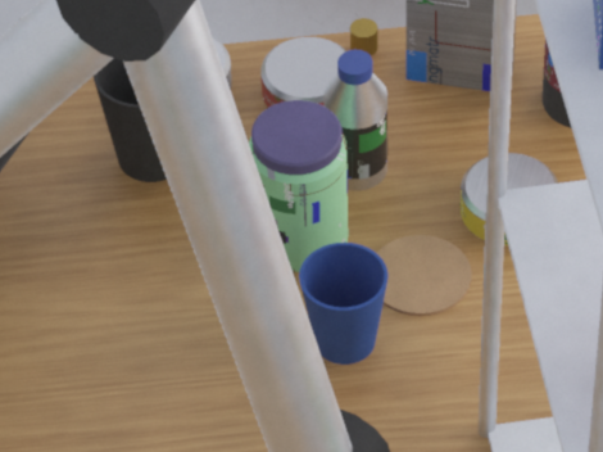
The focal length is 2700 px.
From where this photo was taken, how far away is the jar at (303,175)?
2.23m.
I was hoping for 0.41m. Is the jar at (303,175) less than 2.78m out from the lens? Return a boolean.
True
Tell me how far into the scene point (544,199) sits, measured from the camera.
1.98m.
